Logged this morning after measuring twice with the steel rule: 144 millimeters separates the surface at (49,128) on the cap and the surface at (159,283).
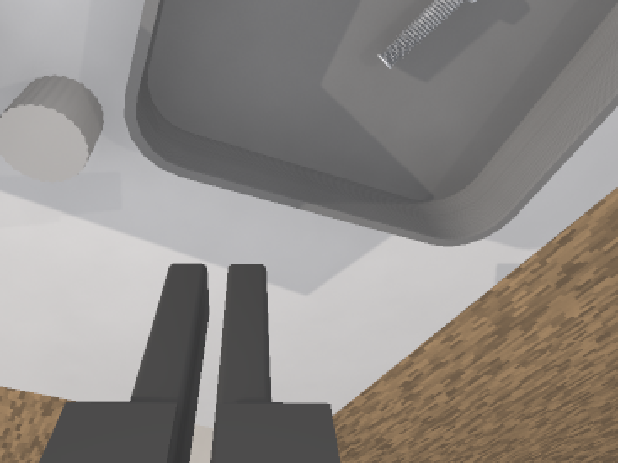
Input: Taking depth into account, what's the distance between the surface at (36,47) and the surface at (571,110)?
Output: Straight line: 256 millimeters.
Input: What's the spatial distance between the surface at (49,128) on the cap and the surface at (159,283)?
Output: That's given as 144 millimeters.
